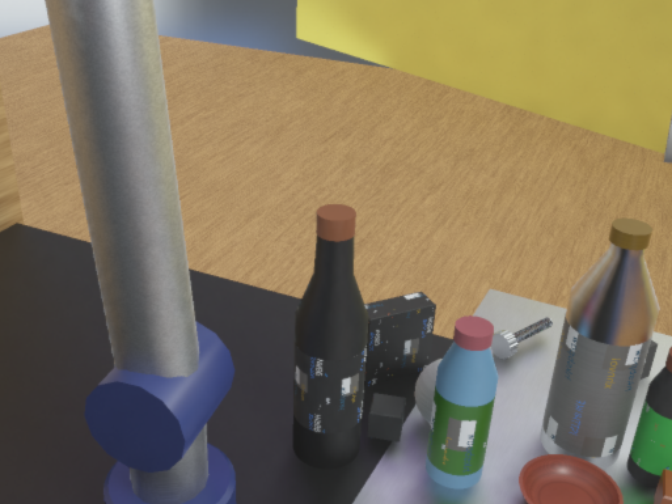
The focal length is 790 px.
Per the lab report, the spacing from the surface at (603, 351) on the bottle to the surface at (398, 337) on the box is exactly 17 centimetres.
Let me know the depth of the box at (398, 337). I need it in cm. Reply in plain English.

The box at (398, 337) is at a depth of 64.4 centimetres.

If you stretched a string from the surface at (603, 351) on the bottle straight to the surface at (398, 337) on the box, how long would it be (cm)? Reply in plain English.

Measured in 3D, the distance from the surface at (603, 351) on the bottle to the surface at (398, 337) on the box is 17 centimetres.

